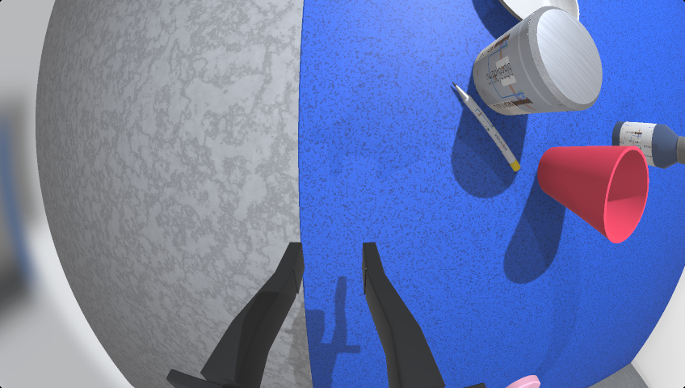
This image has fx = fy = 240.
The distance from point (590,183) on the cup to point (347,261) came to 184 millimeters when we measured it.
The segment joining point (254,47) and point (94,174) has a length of 1134 millimeters.
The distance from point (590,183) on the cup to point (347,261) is 184 millimeters.
